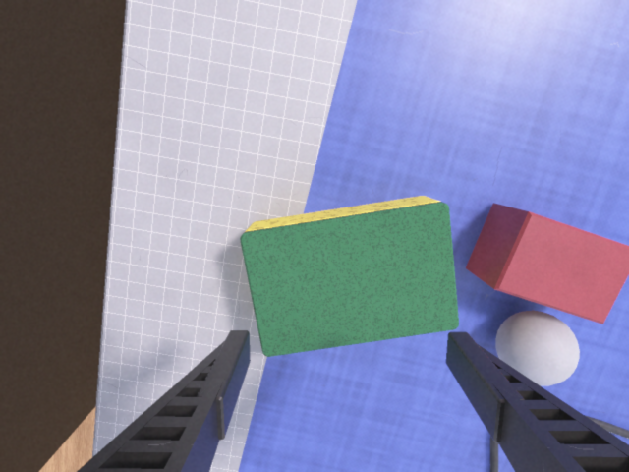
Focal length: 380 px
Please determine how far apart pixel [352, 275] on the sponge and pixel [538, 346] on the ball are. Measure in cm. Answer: Estimated: 10 cm.
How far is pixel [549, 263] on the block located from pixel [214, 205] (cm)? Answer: That's roughly 17 cm.
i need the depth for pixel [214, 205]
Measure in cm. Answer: It's 22 cm away.
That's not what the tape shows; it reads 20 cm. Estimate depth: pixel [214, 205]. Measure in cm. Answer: It's 20 cm, as stated.
